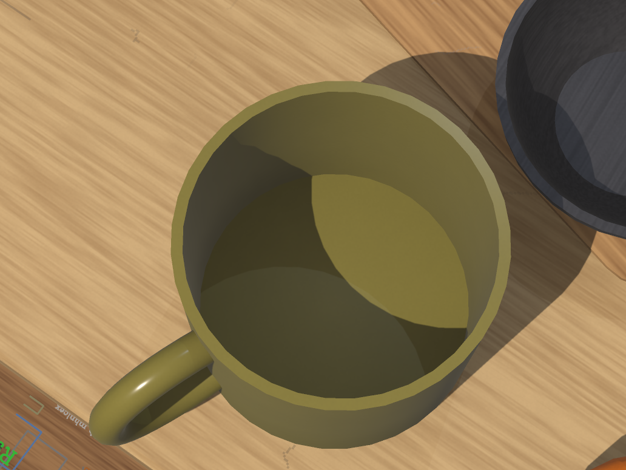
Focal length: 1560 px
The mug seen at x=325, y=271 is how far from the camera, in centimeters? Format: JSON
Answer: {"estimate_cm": 47.2}
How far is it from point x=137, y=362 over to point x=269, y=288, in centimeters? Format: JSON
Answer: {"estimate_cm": 4.5}
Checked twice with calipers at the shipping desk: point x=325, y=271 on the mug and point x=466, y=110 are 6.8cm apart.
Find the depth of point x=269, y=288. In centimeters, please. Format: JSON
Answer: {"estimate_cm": 46.9}
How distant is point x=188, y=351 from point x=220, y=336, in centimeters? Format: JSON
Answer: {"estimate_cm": 6.7}
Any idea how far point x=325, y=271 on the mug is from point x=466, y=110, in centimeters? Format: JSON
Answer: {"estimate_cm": 6.8}
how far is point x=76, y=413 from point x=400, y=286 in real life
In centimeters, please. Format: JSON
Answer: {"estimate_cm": 10.4}
